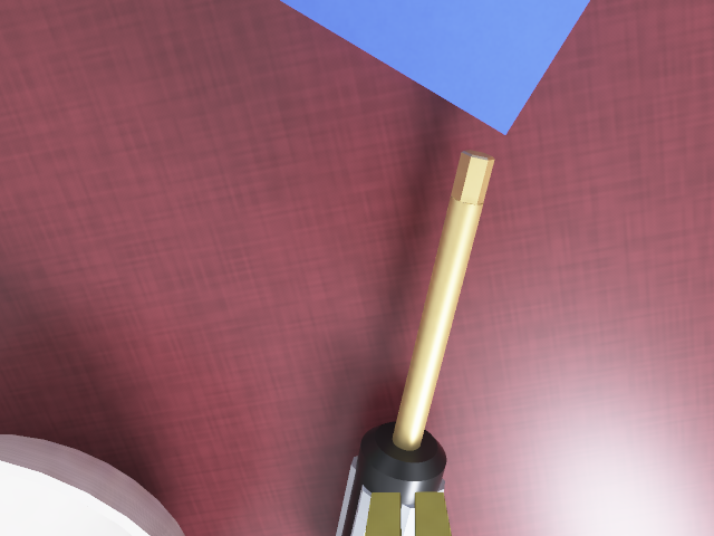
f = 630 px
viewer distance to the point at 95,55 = 14 centimetres
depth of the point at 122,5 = 14 centimetres
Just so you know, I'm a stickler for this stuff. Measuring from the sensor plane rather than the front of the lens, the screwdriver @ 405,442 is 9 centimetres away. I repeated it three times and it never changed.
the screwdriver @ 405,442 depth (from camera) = 9 centimetres
